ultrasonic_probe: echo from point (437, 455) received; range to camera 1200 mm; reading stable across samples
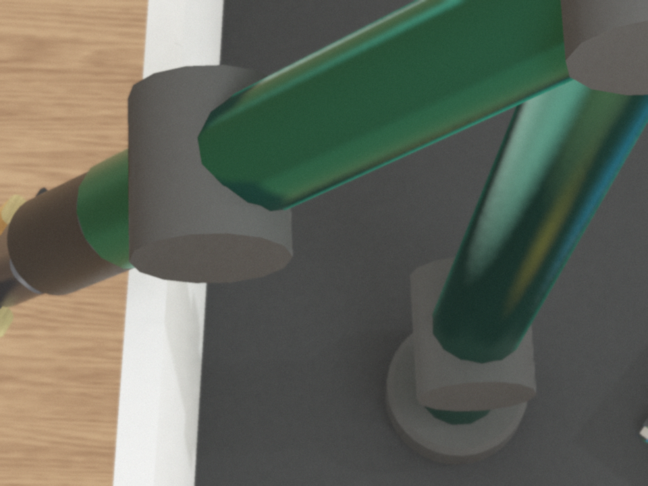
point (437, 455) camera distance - 1200 mm
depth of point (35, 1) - 2095 mm
